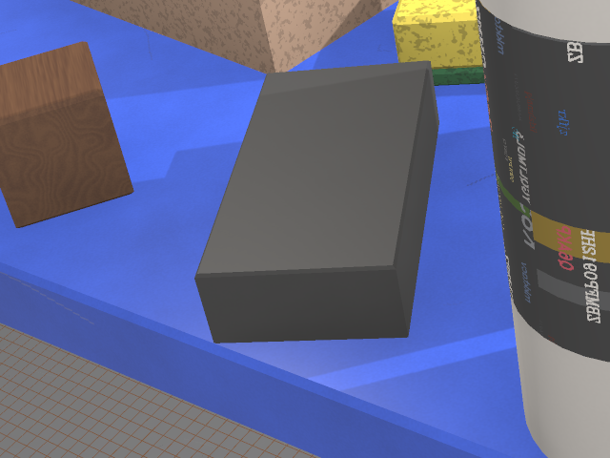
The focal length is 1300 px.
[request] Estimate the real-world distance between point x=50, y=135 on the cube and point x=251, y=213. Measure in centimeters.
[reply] My estimate is 8.2 cm.
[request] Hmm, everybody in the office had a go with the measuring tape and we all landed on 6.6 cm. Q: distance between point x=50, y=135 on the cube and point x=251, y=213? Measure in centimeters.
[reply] 6.6 cm
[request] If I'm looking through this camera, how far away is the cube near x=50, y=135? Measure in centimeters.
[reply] The depth is 32.5 cm.
